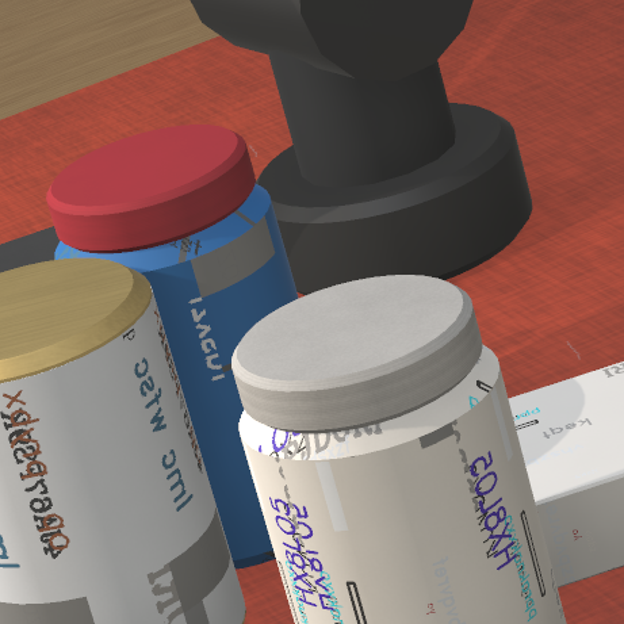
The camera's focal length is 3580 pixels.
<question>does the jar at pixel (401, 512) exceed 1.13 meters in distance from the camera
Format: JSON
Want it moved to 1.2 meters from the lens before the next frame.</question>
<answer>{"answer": false}</answer>
